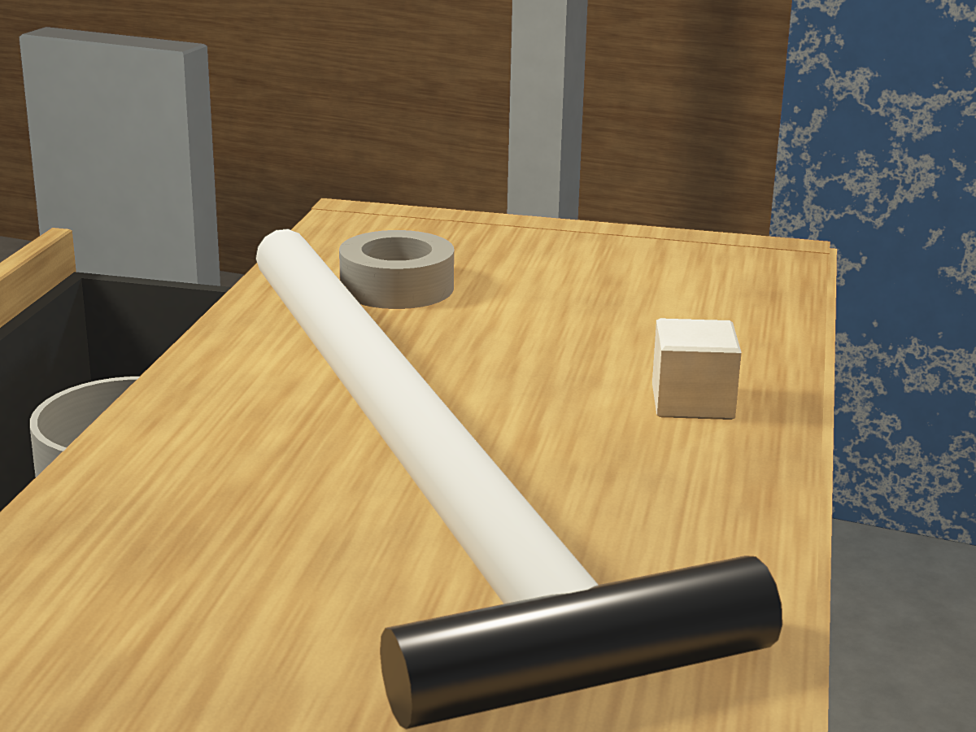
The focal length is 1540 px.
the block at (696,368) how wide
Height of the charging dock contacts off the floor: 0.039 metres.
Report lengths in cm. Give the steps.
Distance from the camera: about 57.6 cm
Opposite edges: (653, 367), (739, 370)
Apparent size = sqrt((739 - 653)^2 + (370 - 367)^2) = 86 px
Actual size = distance from the camera * apparent size / focal length = 57.6 * 86 / 1540 = 3.2 cm
